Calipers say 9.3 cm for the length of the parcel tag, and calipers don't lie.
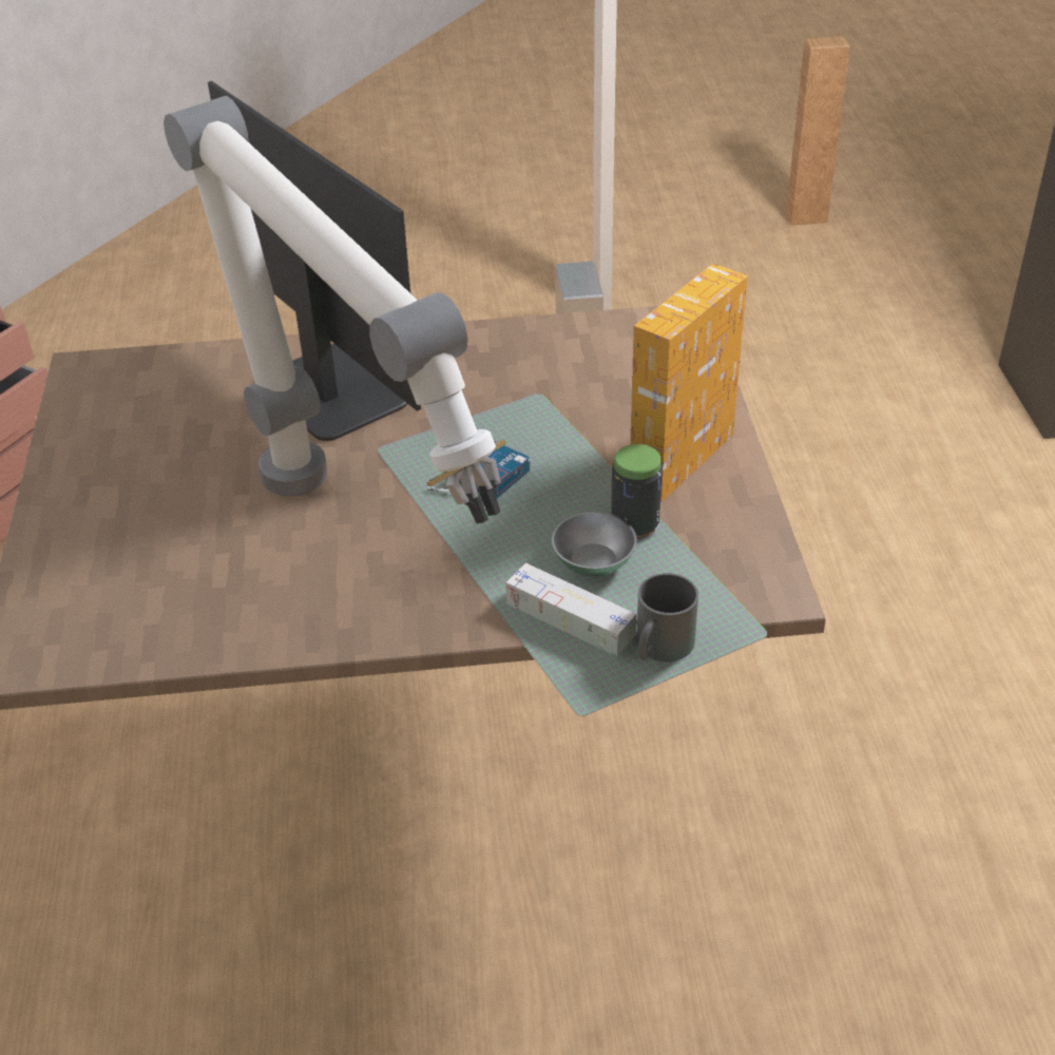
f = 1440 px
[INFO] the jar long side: 12 cm
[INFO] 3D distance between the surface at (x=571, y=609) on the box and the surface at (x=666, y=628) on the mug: 13 cm
